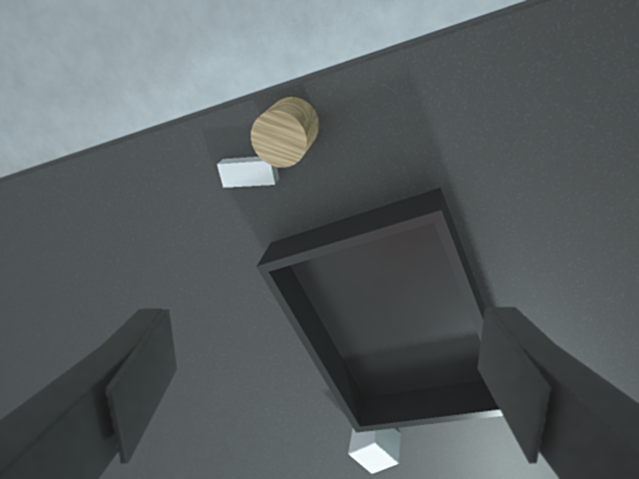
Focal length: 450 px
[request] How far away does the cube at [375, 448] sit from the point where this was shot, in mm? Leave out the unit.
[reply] 455
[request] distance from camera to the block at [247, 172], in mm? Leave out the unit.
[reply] 355
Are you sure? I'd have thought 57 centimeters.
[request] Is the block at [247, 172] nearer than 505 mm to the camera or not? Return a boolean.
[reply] True
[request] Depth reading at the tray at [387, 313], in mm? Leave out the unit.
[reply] 408
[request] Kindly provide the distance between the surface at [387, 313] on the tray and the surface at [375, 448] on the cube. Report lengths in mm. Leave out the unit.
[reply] 153
